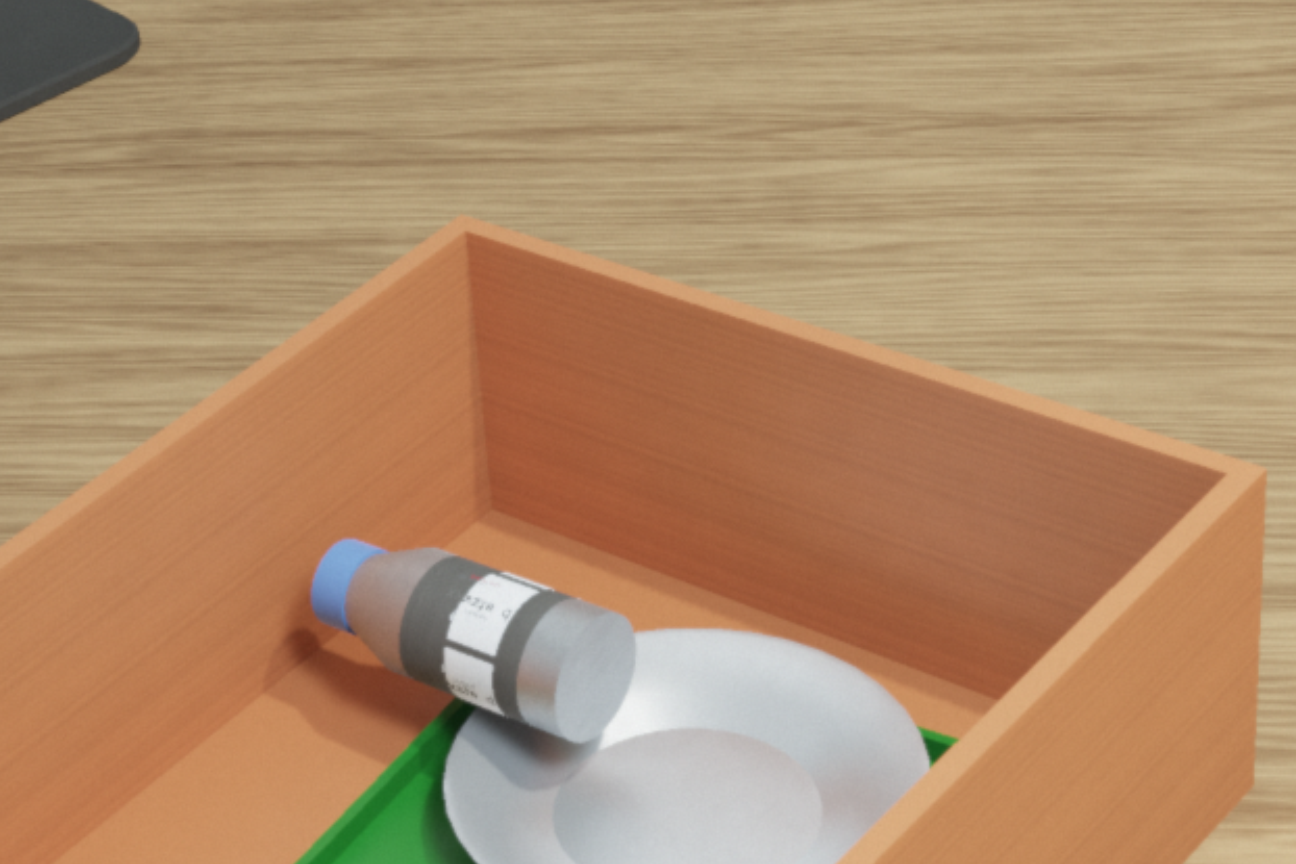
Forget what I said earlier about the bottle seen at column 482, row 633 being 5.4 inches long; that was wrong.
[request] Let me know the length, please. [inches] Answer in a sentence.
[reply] Along its longest axis, the bottle seen at column 482, row 633 measures 4.4 inches.
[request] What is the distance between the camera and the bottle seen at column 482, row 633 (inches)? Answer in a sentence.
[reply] The range from the camera to the bottle seen at column 482, row 633 is 44.6 inches.
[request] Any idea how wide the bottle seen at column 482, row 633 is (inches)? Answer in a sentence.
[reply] The true width of the bottle seen at column 482, row 633 is 1.6 inches.
